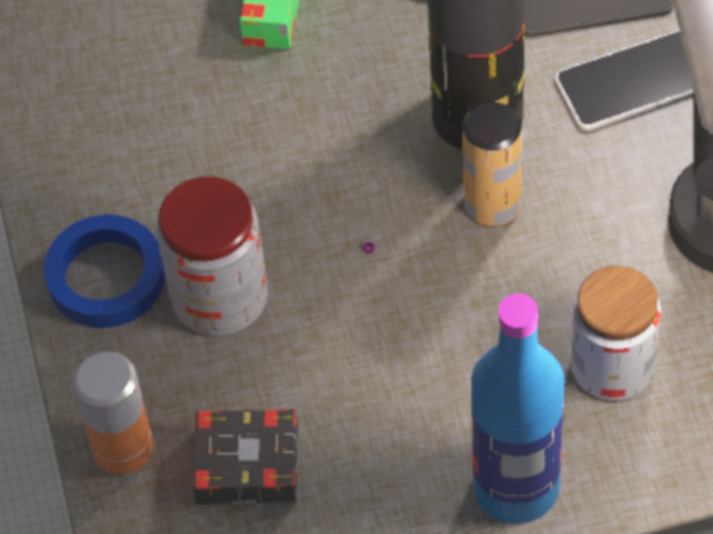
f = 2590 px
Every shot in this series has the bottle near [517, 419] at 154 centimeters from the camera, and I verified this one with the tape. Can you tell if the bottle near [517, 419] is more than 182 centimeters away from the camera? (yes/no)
No
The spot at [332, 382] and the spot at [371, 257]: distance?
10 centimeters
